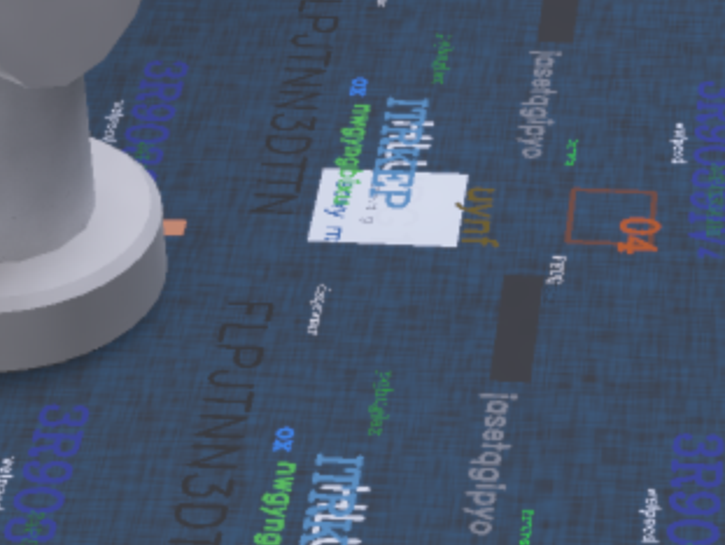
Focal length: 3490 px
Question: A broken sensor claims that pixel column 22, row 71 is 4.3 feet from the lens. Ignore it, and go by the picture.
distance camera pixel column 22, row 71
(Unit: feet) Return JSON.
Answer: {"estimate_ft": 4}

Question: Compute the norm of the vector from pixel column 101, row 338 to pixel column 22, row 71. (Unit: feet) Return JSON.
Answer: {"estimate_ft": 0.4}

